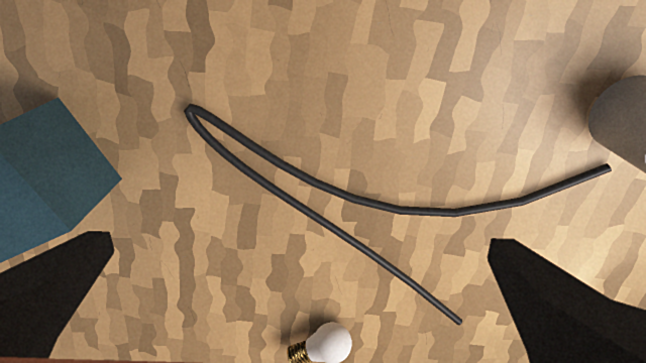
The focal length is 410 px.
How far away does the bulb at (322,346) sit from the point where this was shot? approximately 24.7cm
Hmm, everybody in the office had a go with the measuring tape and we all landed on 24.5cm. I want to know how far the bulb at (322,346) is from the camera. 24.5cm
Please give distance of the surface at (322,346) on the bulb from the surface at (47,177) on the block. approximately 17cm
